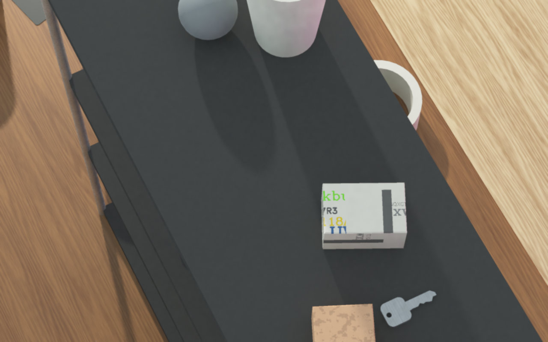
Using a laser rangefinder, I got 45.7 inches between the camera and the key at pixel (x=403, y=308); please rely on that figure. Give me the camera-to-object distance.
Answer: 45.7 inches.
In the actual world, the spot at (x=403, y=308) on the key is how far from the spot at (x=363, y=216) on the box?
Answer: Approx. 2.9 inches.
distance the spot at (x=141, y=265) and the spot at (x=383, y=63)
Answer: Approx. 13.7 inches.
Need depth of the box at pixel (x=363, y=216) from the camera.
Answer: Approx. 45.5 inches.
